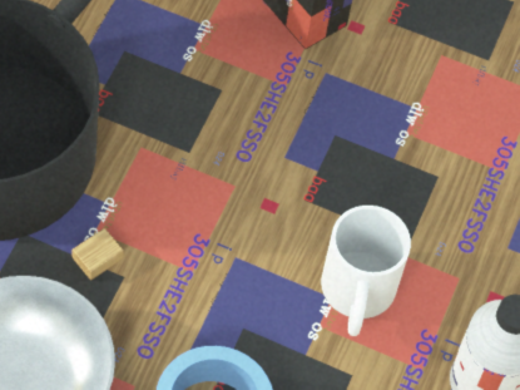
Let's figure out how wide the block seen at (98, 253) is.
0.04m
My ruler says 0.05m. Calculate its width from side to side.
0.05m
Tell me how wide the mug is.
0.08m
